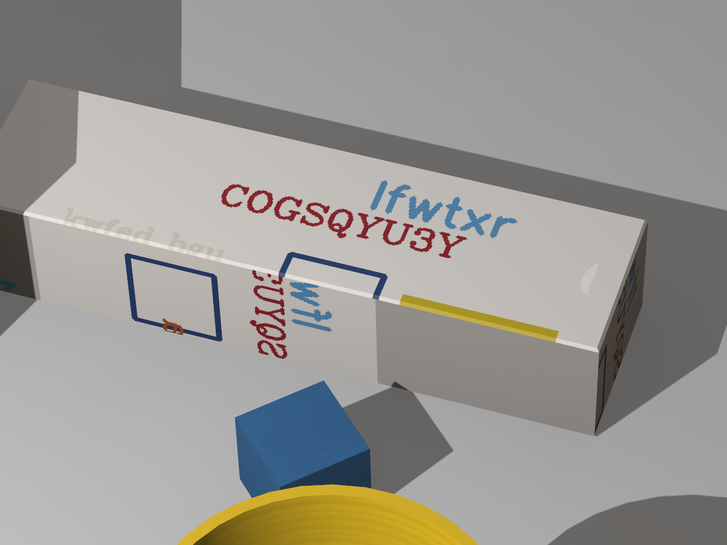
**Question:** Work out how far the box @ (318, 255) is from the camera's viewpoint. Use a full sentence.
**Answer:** The z-distance from the camera to the box @ (318, 255) is 850 mm.

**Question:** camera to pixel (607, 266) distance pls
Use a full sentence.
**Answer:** The z-distance from the camera to pixel (607, 266) is 846 mm.

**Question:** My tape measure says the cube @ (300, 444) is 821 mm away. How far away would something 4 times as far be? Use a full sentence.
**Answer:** That would be 3284 mm.

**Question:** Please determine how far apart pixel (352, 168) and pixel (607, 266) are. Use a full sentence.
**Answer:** The 3D distance between pixel (352, 168) and pixel (607, 266) comes to 79 mm.

